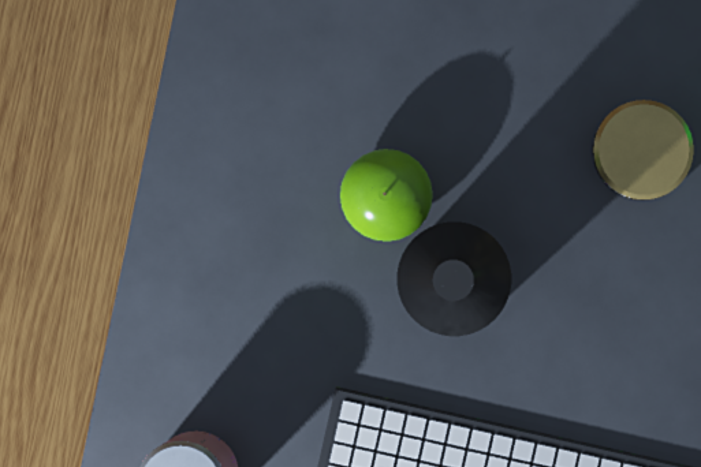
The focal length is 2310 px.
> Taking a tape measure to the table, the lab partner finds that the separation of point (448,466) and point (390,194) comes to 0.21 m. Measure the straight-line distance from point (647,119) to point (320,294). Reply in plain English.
The vector from point (647,119) to point (320,294) has a length of 0.27 m.
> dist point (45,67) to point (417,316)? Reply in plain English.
The Euclidean distance from point (45,67) to point (417,316) measures 1.05 m.
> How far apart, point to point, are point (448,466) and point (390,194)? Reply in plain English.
Point (448,466) and point (390,194) are 0.21 m apart.
